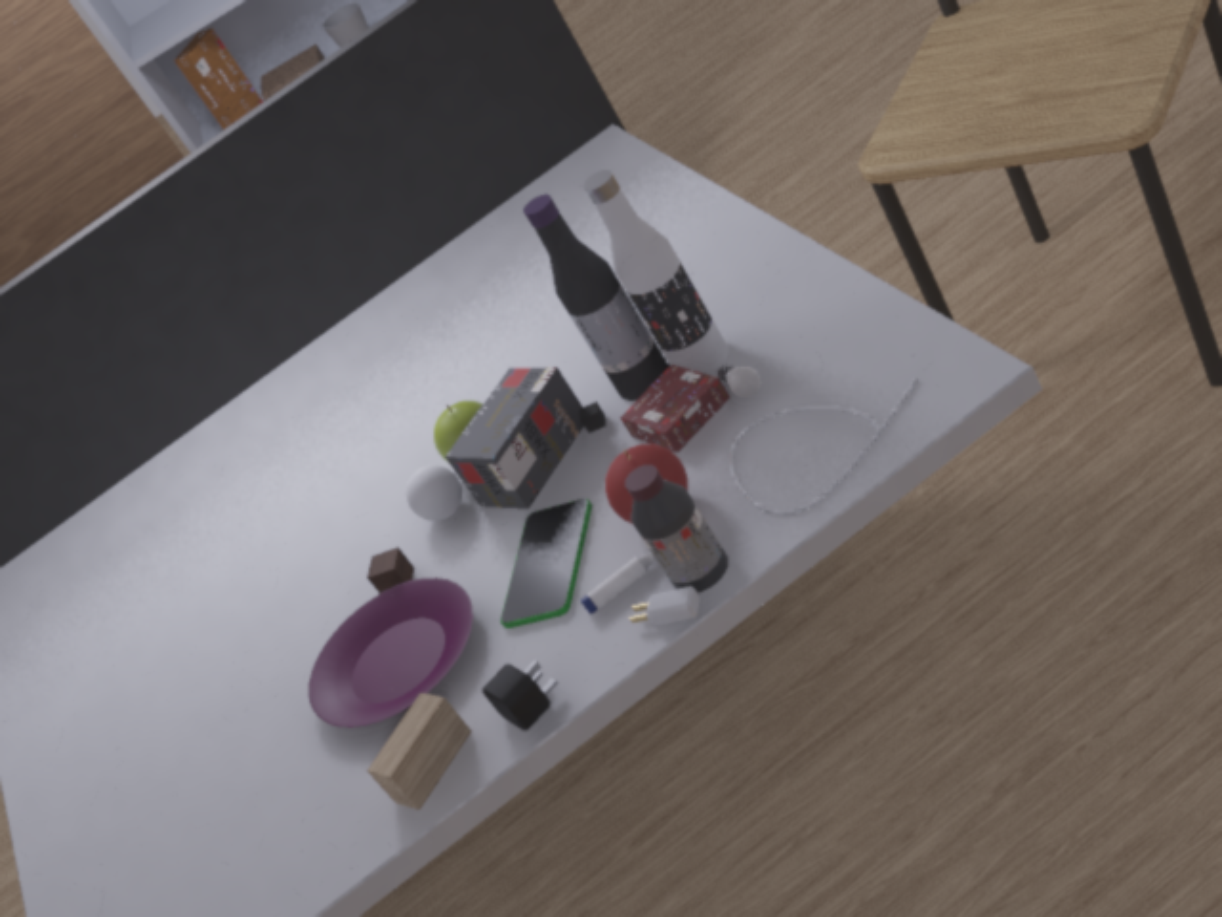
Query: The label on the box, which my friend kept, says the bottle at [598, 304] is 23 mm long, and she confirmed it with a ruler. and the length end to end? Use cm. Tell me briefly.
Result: That 23 mm doesn't fit this picture. I'd estimate 23 cm.
